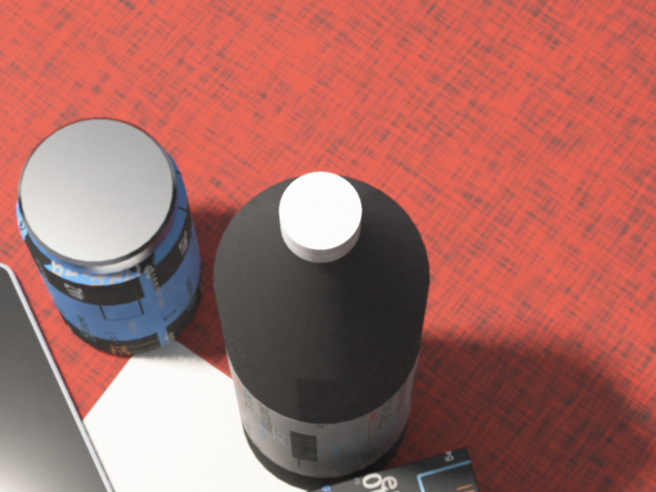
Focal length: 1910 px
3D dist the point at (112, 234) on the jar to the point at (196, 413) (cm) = 15.9
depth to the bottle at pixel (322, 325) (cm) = 74
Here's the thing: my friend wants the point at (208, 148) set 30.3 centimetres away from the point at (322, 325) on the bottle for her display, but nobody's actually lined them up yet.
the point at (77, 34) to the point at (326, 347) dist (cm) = 38
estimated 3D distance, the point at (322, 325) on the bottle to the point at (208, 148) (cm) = 32.1
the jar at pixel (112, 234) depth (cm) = 87
